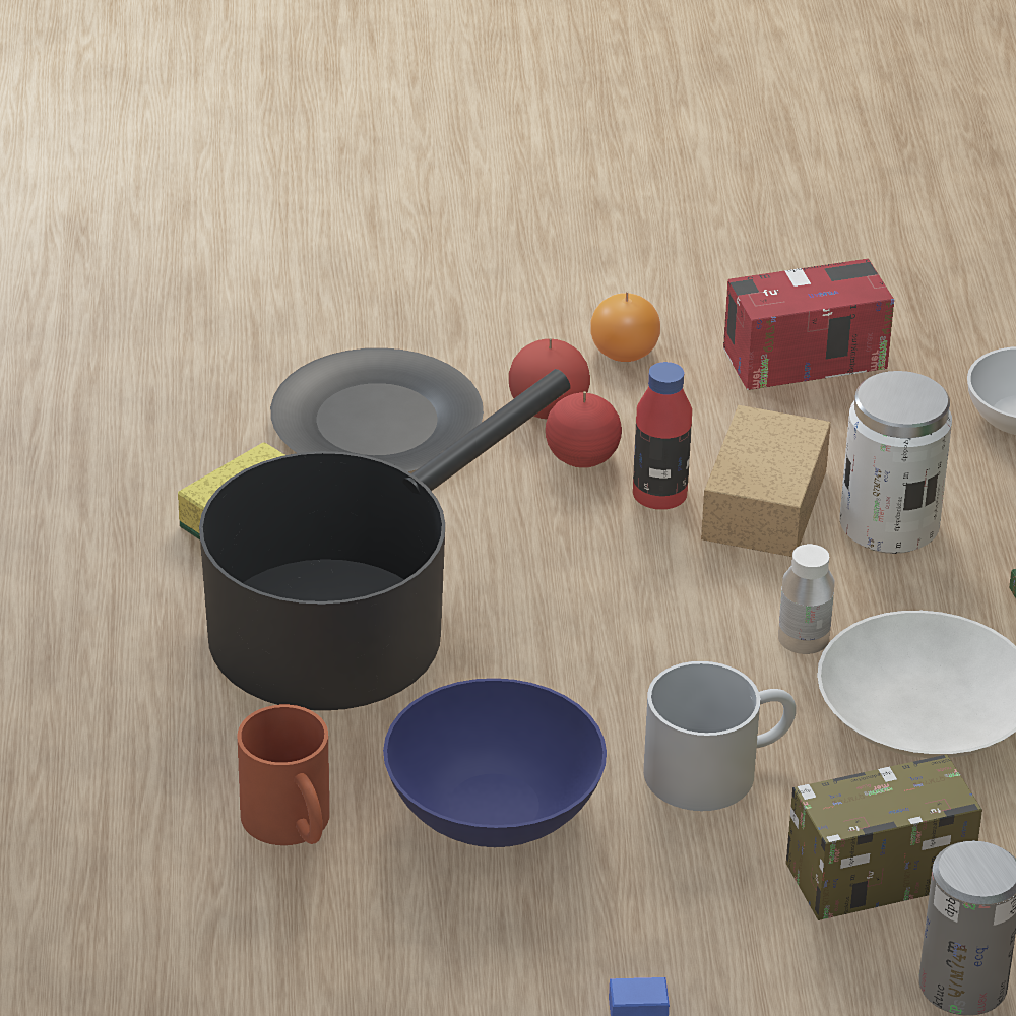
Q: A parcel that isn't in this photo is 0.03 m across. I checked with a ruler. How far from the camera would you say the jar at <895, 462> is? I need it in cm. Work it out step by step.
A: Physical size ~ 8.6 cm
Edges: (845, 456), (946, 468)
Apparent size = sqrt((946 - 845)**2 + (468 - 456)**2) = 102 px
Focal length ~ 3580 px
Distance = focal length * physical size / apparent size = 3580 * 8.6 / 102 = 301.8 cm
